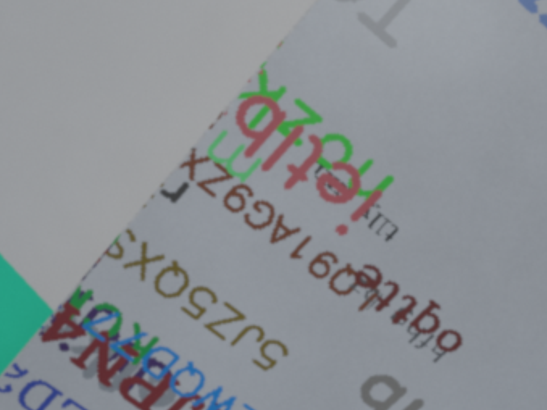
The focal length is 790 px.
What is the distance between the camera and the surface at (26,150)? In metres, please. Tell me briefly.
The depth is 0.189 m.
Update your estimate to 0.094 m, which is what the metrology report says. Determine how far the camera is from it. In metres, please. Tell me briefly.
0.094 m, as you mentioned.
